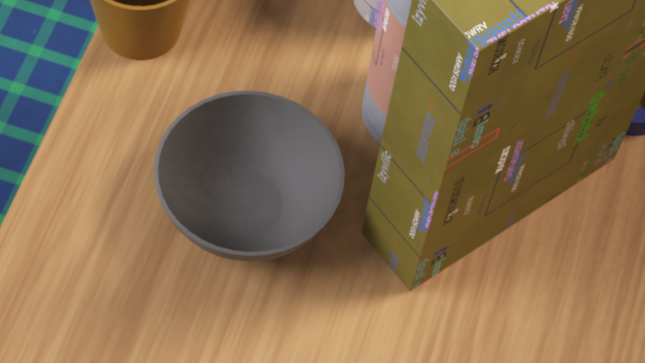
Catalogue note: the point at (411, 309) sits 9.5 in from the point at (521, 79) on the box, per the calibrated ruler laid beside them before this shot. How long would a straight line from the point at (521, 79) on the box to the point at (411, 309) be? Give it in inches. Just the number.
9.5
